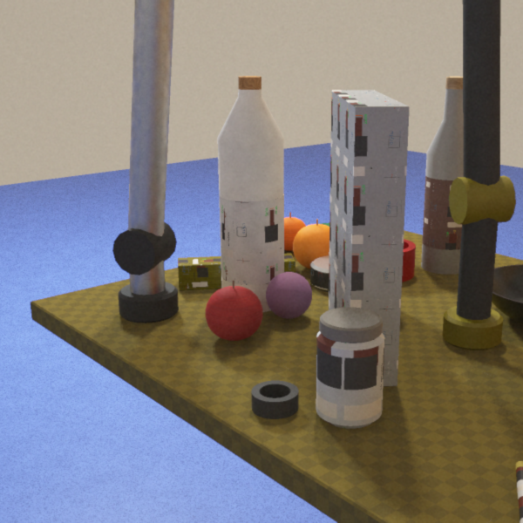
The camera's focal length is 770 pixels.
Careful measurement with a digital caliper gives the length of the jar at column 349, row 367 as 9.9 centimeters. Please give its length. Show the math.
Actual size ≈ 9.9 cm (given)
Answer: 9.9 cm
